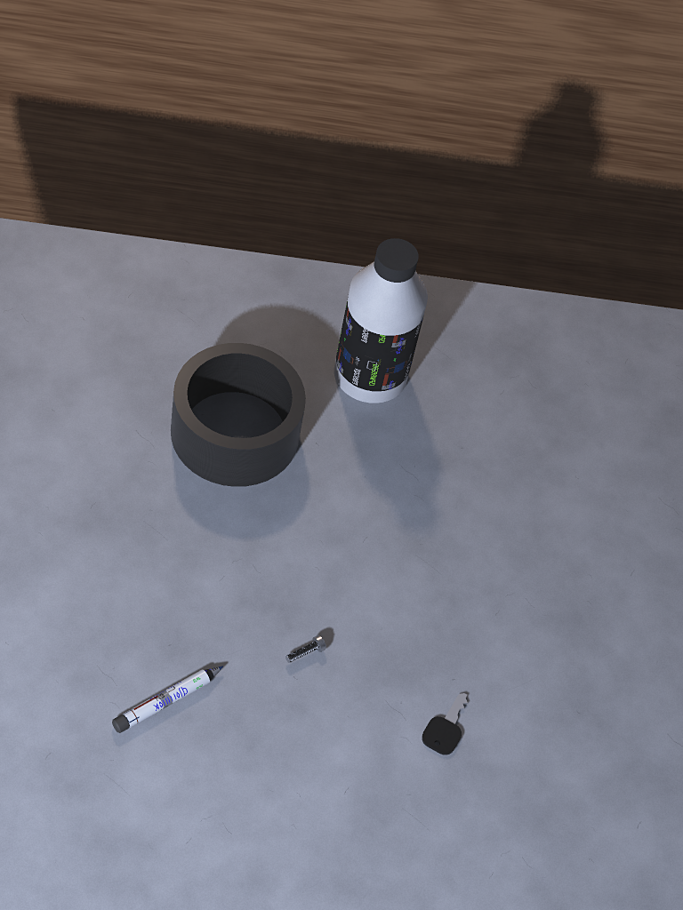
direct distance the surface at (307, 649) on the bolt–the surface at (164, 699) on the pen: 11 centimeters
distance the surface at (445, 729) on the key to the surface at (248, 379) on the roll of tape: 31 centimeters
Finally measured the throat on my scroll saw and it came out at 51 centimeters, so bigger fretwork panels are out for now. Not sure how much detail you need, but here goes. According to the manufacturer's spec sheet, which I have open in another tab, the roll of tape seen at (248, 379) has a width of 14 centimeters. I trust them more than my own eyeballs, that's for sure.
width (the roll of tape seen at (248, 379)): 14 centimeters
